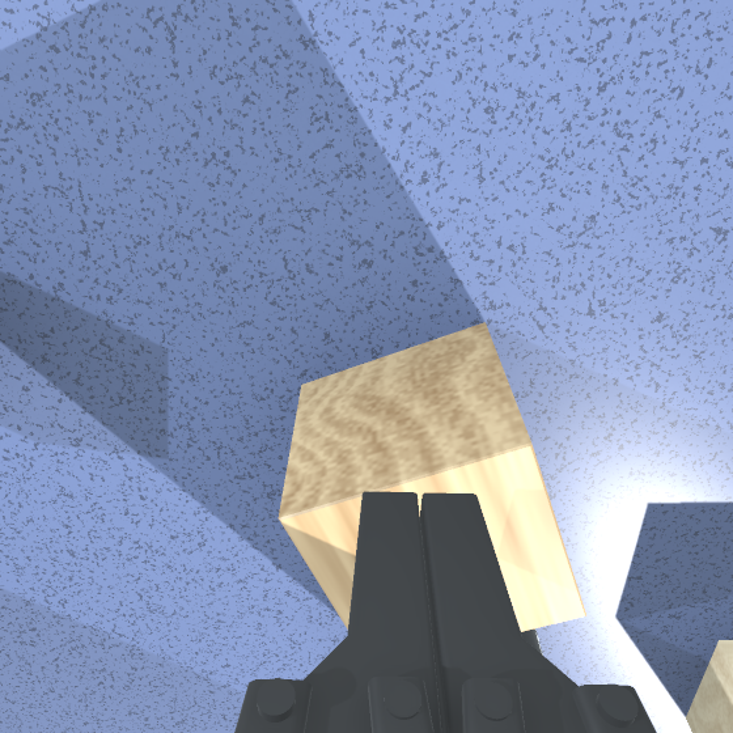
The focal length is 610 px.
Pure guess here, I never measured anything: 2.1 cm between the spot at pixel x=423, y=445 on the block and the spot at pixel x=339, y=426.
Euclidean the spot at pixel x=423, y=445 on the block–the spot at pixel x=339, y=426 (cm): 2.8
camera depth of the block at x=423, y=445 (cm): 14
